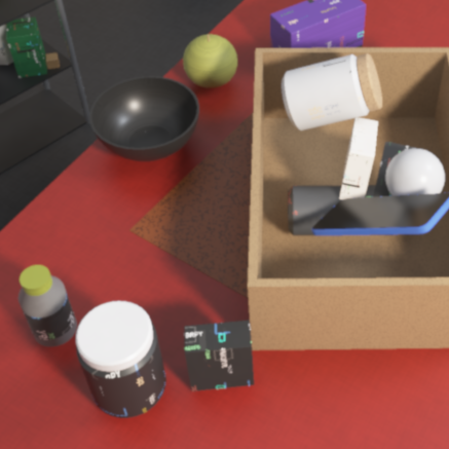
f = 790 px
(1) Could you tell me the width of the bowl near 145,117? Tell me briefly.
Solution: The bowl near 145,117: about 143 millimeters.
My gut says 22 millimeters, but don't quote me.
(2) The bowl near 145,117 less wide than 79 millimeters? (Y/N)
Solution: N.
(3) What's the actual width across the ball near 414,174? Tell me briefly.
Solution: I'd estimate 62 millimeters.
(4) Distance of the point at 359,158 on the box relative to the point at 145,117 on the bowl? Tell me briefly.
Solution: Somewhere around 359 millimeters.
